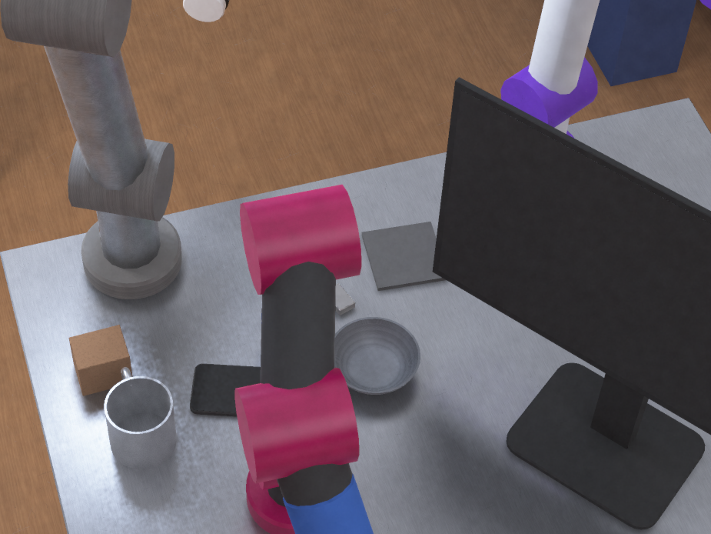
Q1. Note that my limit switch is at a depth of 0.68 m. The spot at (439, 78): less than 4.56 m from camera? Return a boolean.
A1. True

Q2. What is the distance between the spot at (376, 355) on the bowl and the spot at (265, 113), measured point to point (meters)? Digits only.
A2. 1.37

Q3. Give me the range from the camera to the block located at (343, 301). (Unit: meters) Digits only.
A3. 2.19

